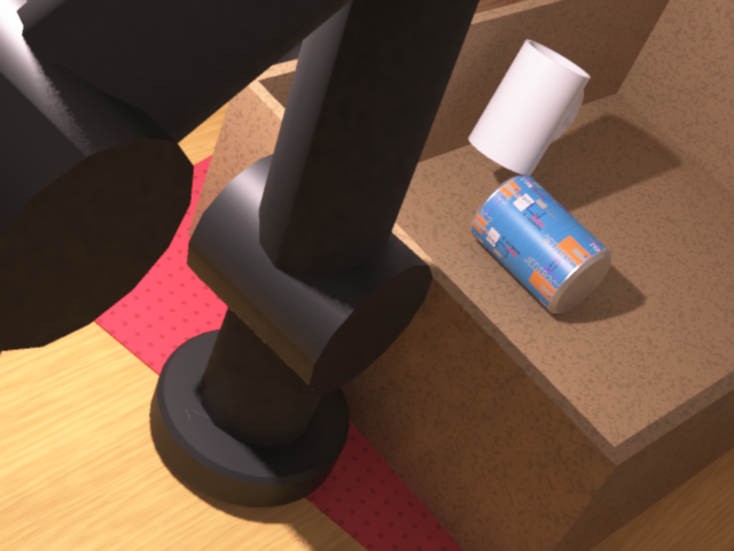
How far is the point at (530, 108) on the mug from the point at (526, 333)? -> 7.7 inches.
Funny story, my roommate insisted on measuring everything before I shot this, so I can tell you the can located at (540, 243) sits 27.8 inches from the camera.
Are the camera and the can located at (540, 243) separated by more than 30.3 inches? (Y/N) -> N.
